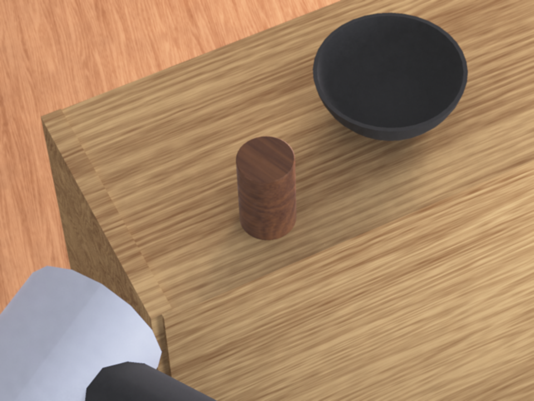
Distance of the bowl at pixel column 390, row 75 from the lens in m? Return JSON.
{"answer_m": 1.33}
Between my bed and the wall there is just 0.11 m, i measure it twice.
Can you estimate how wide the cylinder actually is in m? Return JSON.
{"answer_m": 0.04}
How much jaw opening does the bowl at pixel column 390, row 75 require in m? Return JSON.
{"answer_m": 0.11}
